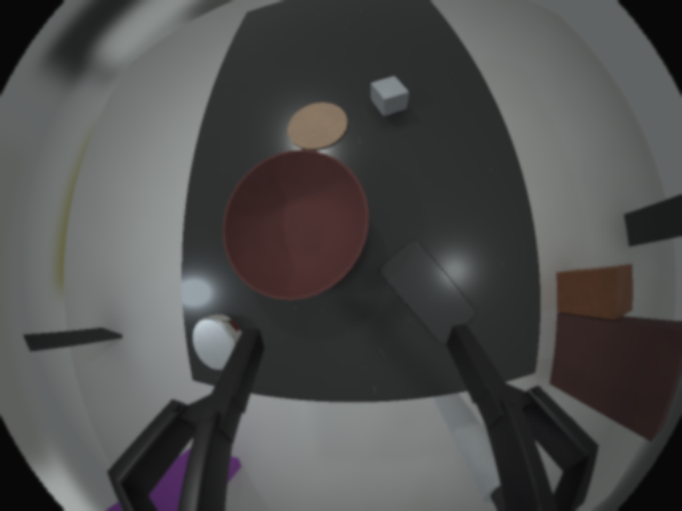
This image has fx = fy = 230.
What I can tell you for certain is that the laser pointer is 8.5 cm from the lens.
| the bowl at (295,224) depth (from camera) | 32.7 cm. |
